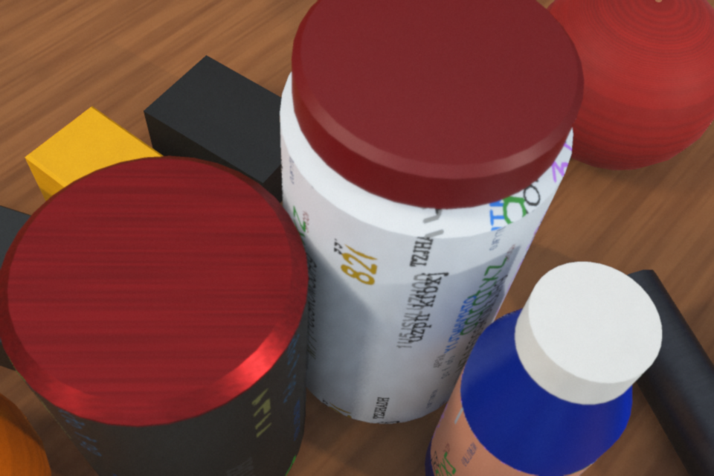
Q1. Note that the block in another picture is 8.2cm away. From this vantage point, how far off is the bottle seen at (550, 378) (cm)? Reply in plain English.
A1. The camera is separated from the bottle seen at (550, 378) by 17.4cm.

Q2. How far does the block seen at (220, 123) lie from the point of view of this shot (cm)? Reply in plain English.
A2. The z-distance from the camera to the block seen at (220, 123) is 31.9cm.

